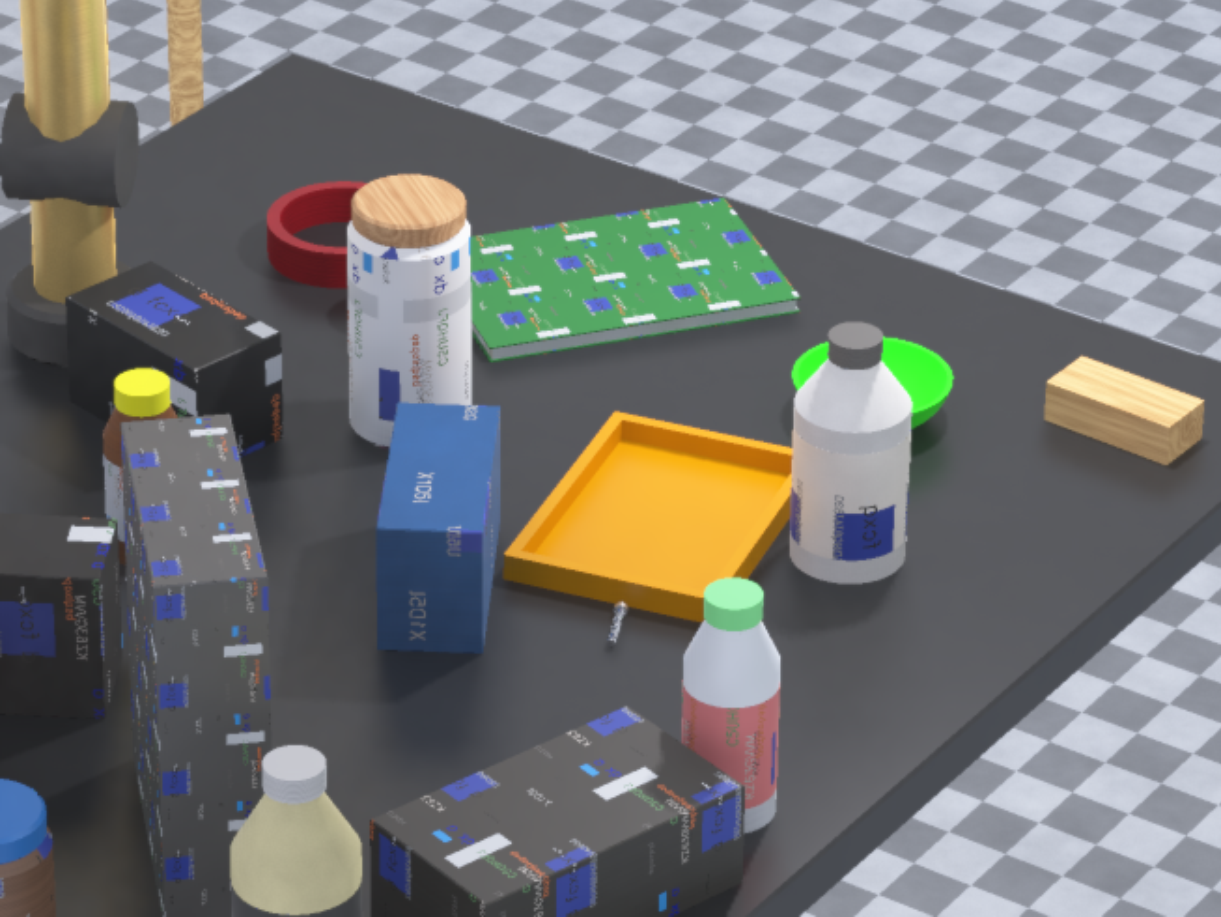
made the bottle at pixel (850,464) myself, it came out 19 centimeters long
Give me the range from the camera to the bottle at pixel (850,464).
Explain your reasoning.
Real size = 19.0 cm, as given
Edge pixels: (845, 583), (856, 322)
Size in pixels = sqrt((856 - 845)**2 + (583 - 322)**2) = 261 px
Focal length ~ 5550 px
Depth = focal length * real size / size in pixels = 5550 * 19.0 / 261 = 404.0 cm
